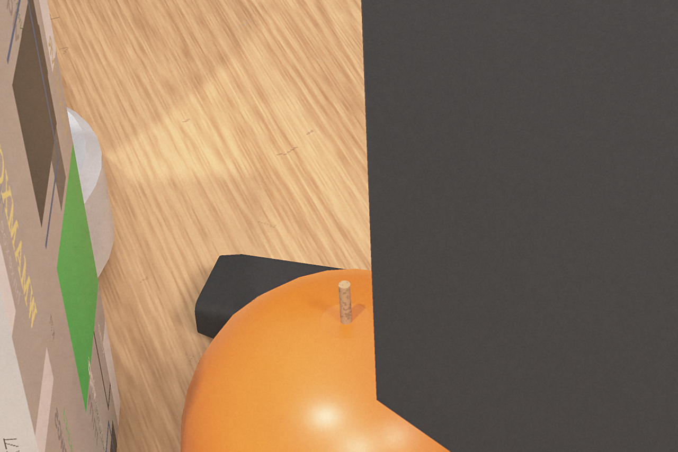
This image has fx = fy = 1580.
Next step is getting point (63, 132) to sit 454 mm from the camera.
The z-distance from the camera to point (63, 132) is 352 mm.
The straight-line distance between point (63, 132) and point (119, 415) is 95 mm.
